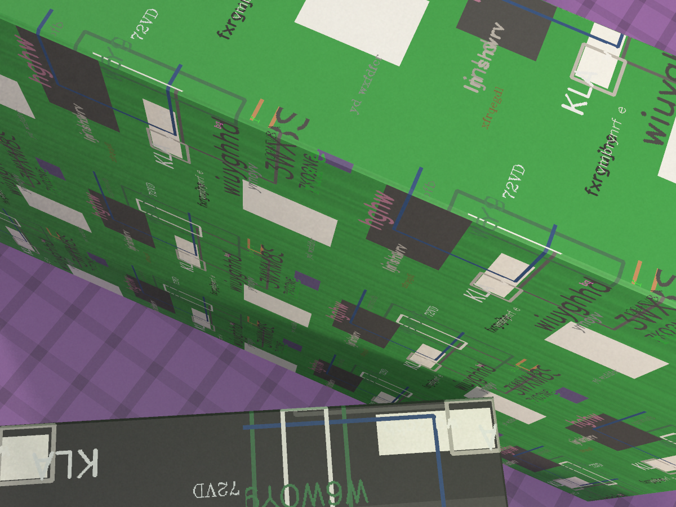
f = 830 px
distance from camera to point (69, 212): 26 cm
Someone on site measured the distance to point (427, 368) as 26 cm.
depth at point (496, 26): 17 cm
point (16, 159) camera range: 24 cm
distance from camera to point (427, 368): 26 cm
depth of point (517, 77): 17 cm
